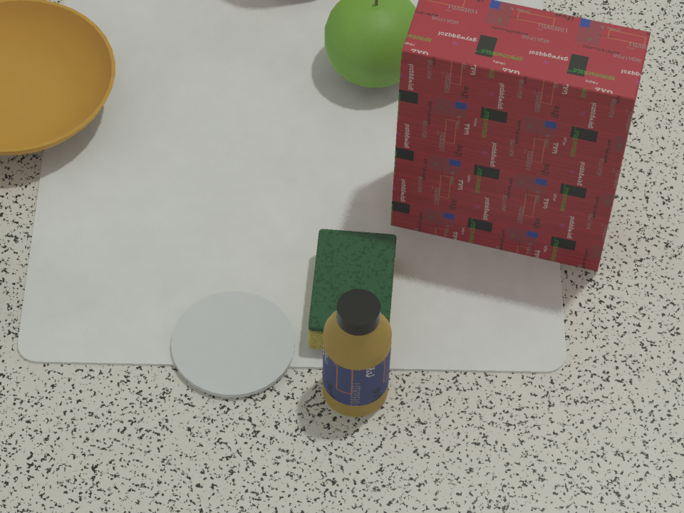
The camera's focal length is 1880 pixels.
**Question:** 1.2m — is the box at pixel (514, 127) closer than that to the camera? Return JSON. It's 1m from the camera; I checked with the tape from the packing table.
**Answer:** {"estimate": true}

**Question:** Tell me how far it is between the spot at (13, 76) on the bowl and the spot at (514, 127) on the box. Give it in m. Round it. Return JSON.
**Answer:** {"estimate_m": 0.3}

